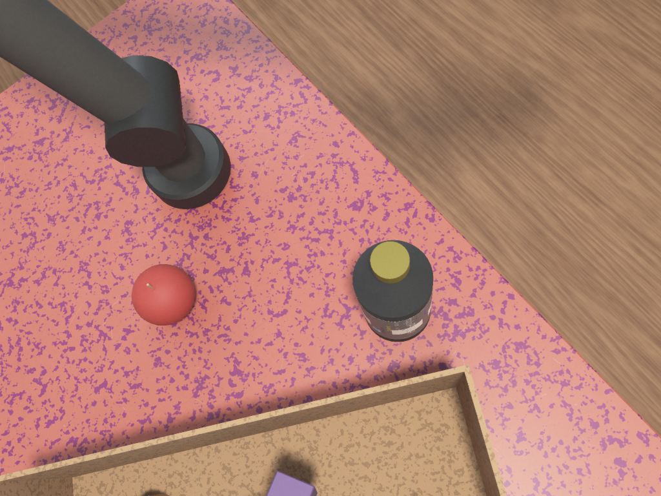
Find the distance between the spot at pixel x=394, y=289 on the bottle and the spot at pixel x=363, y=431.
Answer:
17.6 centimetres.
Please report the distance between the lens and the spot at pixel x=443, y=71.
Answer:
148 centimetres.
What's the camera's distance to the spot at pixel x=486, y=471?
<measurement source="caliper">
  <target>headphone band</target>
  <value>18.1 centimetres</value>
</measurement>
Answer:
49.6 centimetres.
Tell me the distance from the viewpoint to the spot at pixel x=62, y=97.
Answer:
76.2 centimetres.
